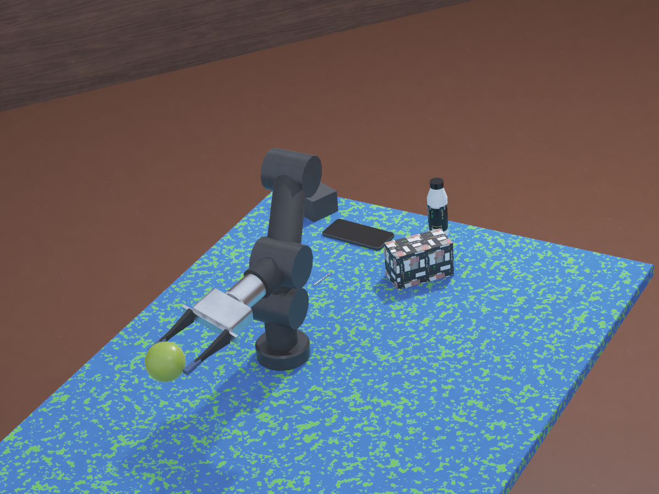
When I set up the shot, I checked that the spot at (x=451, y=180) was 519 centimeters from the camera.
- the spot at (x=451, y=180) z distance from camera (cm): 519
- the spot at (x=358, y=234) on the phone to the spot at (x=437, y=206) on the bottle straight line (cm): 19
